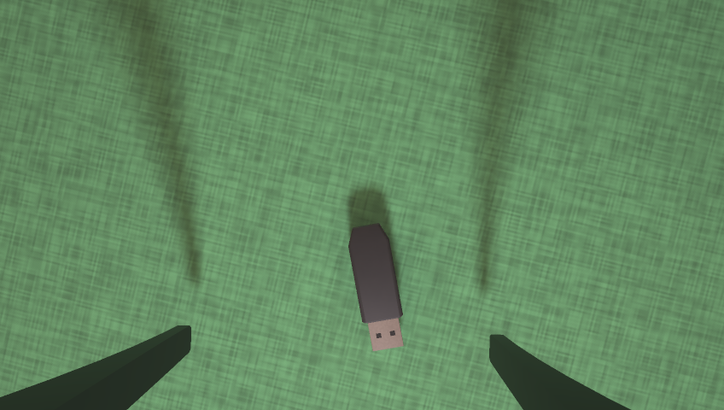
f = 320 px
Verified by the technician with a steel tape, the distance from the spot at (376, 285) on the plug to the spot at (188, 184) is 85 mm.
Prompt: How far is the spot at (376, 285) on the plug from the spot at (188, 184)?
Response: The stated value is 85 mm.

